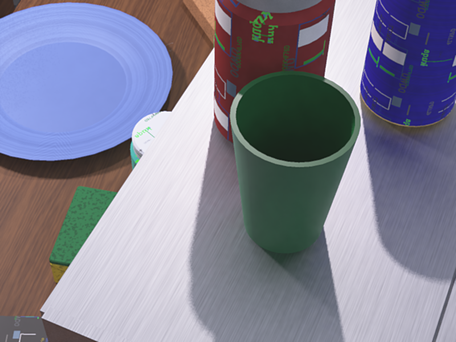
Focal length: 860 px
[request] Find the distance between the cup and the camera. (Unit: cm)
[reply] 51.3
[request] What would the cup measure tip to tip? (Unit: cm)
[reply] 10.7
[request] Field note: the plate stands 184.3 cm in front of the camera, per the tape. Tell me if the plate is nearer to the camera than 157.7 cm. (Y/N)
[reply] N
